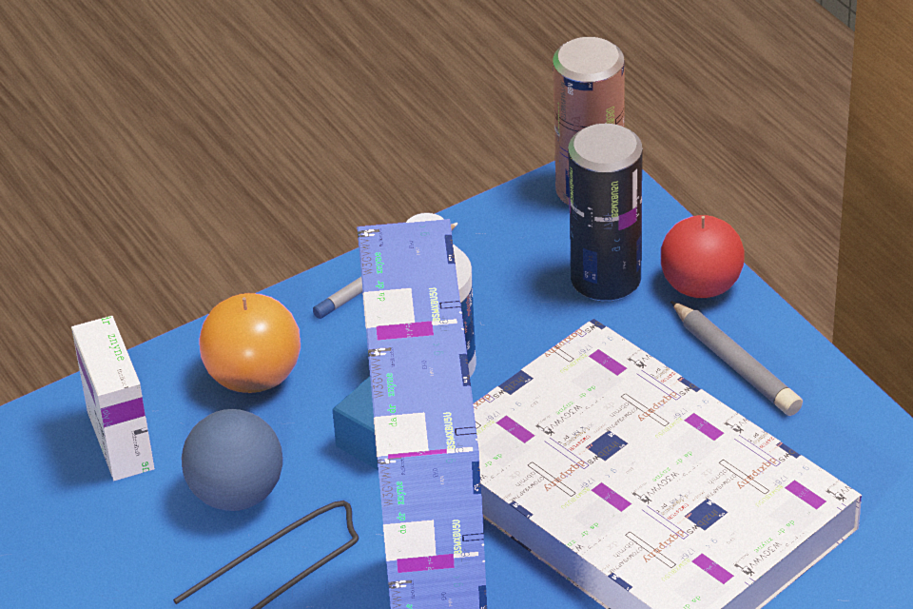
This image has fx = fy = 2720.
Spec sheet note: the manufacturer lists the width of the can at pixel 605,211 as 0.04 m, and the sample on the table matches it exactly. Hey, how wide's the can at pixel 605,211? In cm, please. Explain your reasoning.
Physical size = 4.0 cm (your figure)
Answer: 4.0 cm
